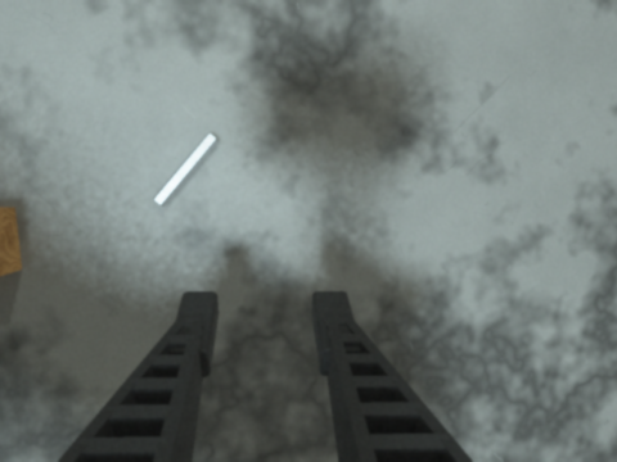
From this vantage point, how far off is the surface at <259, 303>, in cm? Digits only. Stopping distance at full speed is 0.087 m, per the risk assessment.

18.4

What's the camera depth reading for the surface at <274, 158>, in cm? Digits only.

18.2

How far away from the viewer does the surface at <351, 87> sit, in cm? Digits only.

18.8

